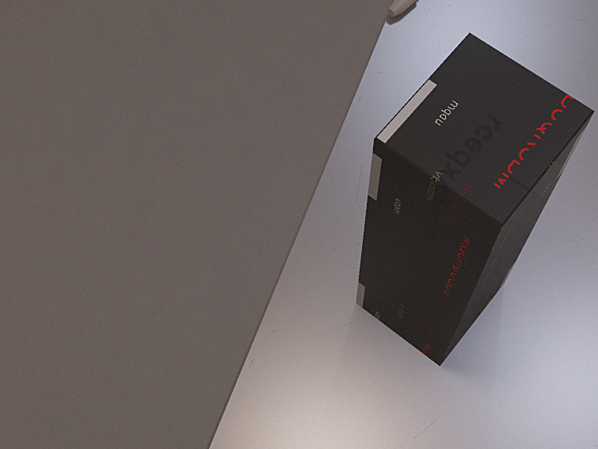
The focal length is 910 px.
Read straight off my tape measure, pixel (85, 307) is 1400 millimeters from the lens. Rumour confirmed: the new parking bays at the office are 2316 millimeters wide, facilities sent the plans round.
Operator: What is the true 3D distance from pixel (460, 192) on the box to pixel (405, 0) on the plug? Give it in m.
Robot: About 0.311 meters
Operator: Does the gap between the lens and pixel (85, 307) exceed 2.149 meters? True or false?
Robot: False
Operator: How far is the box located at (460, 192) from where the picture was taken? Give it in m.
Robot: About 0.358 meters
